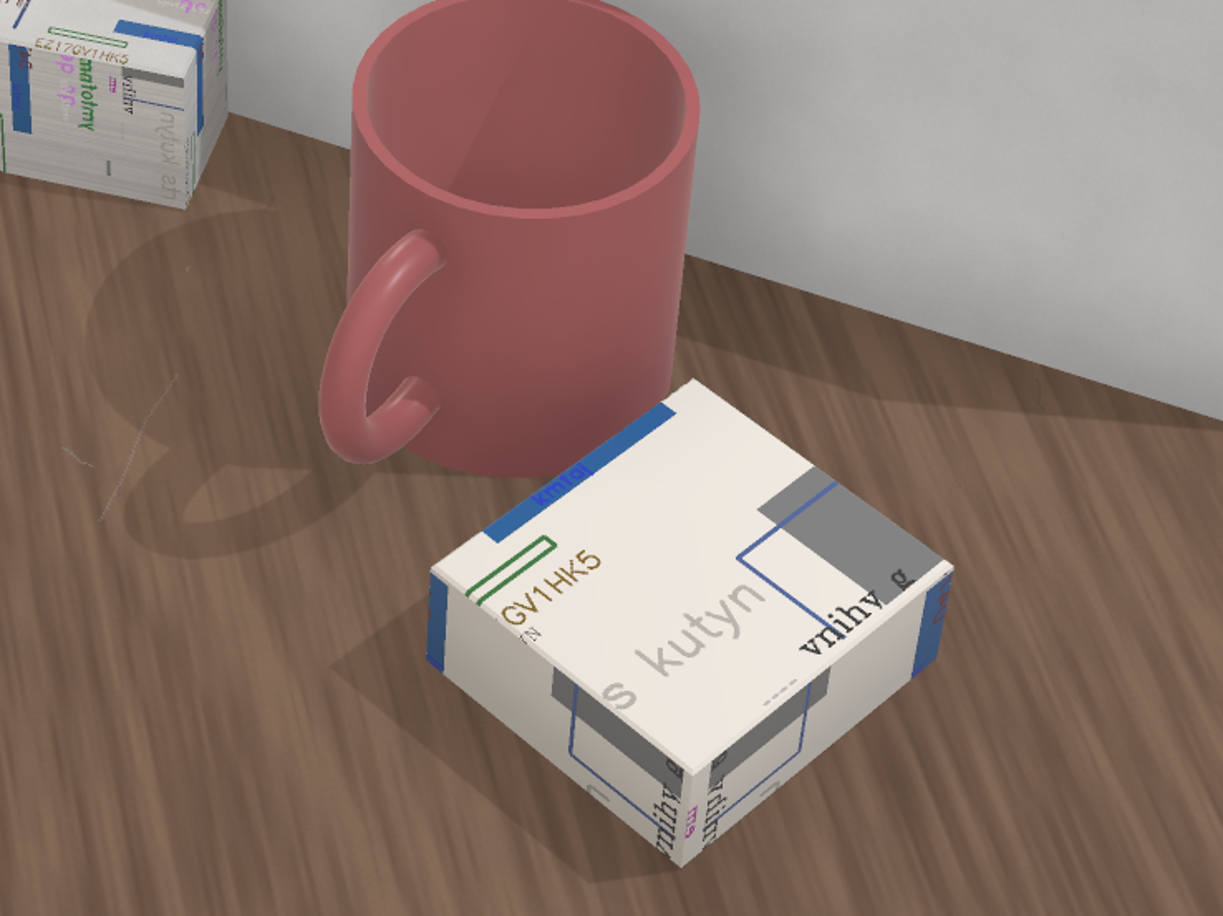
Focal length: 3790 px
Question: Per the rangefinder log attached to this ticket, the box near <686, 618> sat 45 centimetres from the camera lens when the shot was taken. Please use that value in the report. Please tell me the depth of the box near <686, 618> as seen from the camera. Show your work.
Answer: Distance = 45.0 cm, as given
So the depth is 45.0 cm.
